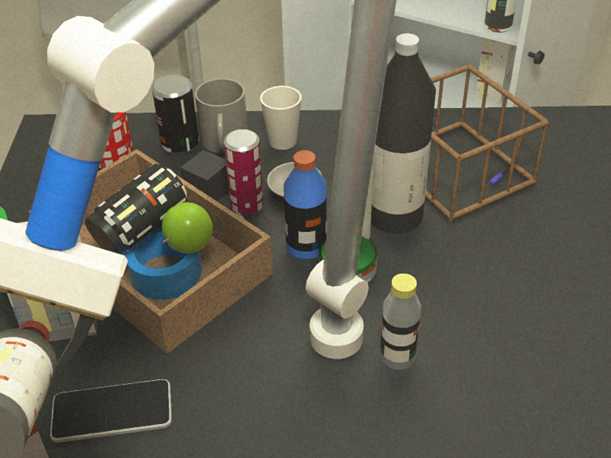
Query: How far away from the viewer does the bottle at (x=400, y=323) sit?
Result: About 1.042 m.
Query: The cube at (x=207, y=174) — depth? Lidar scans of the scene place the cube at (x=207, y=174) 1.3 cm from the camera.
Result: That 1.3 cm doesn't fit this picture. I'd estimate 1.316 m.
